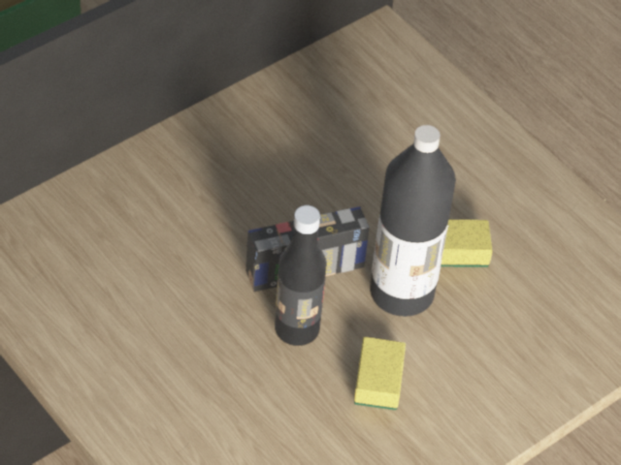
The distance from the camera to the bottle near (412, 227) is 2.3 m.
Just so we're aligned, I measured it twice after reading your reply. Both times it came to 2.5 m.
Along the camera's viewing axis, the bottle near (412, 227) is 2.5 m out.
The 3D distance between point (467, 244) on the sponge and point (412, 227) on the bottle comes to 0.2 m.
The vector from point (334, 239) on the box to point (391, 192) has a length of 0.2 m.
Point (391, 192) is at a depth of 2.5 m.
